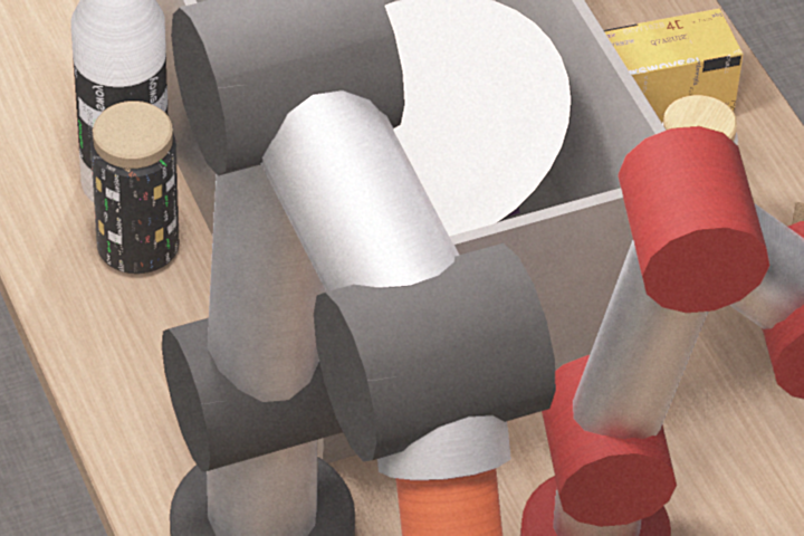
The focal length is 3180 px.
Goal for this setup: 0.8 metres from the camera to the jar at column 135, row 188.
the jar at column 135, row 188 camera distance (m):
2.5
